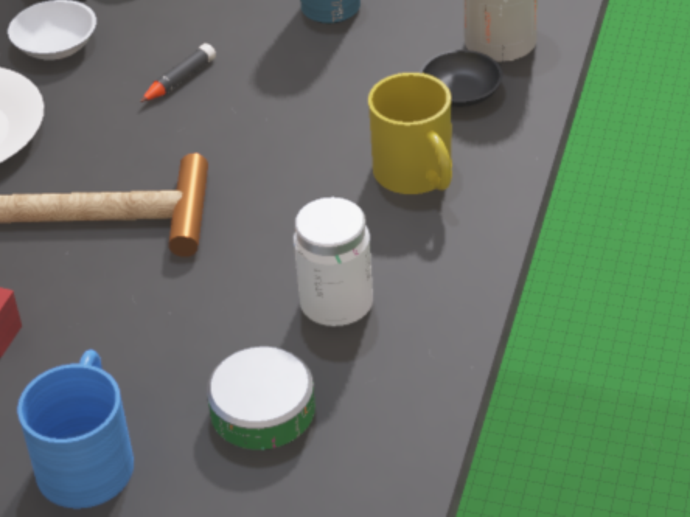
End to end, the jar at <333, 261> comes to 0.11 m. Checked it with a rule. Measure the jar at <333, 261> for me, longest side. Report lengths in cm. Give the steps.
Actual size = 11.0 cm (as stated)
Answer: 11.0 cm
